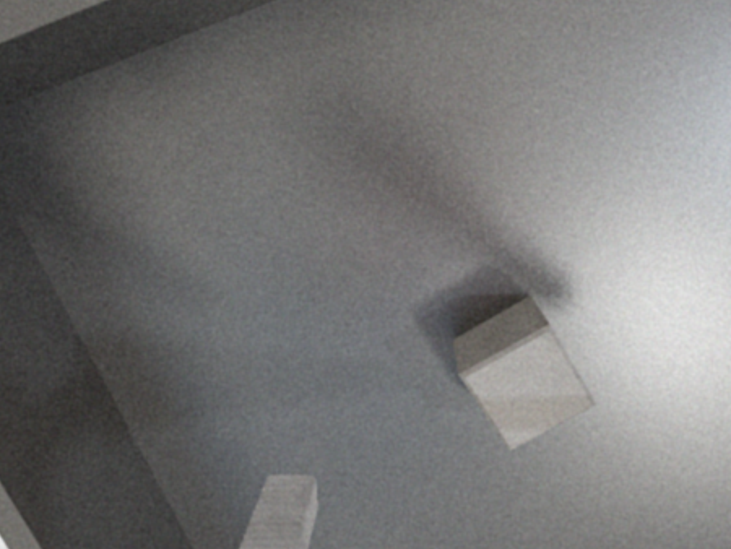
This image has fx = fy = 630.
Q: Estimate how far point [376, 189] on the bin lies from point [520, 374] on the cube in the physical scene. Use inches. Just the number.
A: 2.5
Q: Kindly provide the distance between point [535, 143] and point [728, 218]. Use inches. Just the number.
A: 2.3
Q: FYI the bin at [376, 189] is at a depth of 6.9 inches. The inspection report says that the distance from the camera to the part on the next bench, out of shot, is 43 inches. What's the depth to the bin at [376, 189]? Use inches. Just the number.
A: 6.9
